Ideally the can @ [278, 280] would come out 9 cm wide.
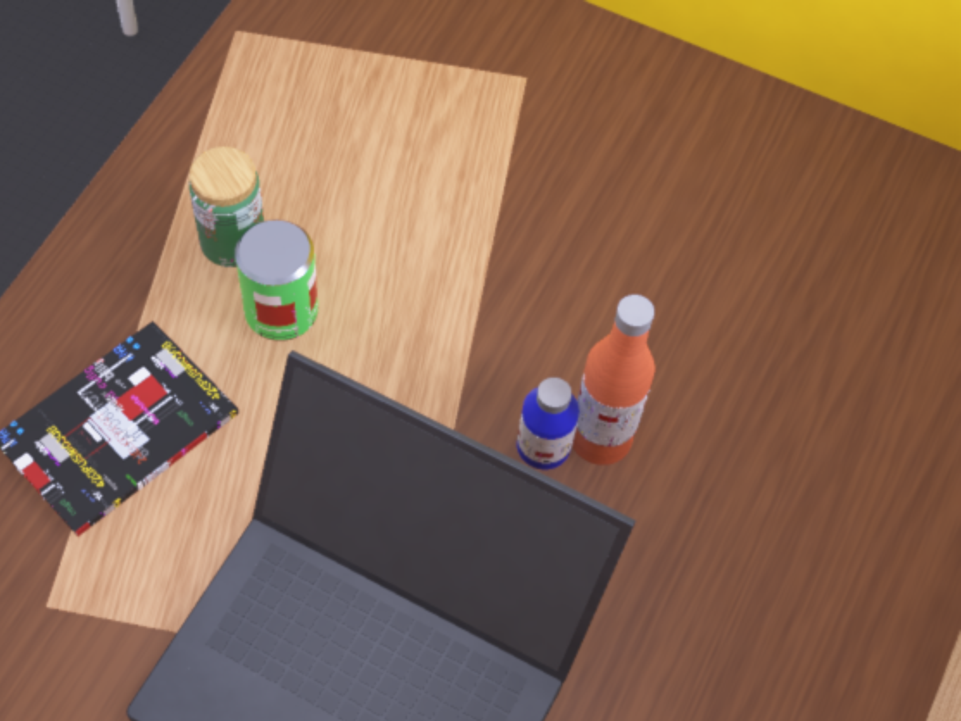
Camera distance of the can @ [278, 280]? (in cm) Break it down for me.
Physical span ≈ 6.9 cm
Endpoints: (240, 284), (314, 275)
Span in the image = √((314 - 240)² + (284 - 275)²) = 75 px
Focal length ≈ 1520 px
Distance = focal length · physical span / span in the image = 1520 · 6.9 / 75 = 139.8 cm
